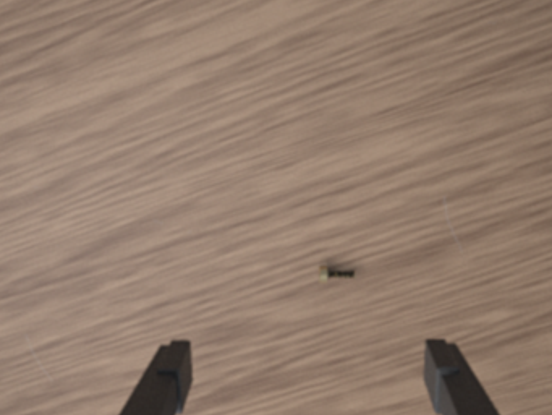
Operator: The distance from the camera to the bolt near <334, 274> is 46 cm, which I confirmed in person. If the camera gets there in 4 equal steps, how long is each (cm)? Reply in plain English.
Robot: That would be 11.5 cm.
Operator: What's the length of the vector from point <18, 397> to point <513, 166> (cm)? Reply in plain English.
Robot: Straight line: 45 cm.
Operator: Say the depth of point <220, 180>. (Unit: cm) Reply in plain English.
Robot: 45.2 cm.
